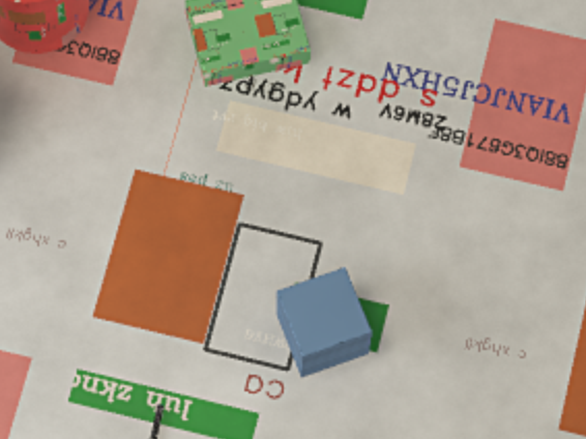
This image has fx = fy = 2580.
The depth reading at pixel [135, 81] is 7 ft.
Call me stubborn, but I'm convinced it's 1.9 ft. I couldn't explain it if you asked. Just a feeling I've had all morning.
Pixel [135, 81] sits 7 ft from the camera.
